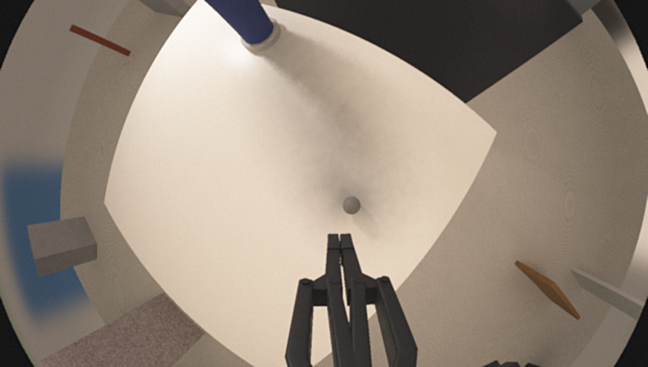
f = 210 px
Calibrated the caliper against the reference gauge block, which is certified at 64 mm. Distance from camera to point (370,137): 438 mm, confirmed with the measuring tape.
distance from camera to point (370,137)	438 mm.
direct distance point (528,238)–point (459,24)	1674 mm.
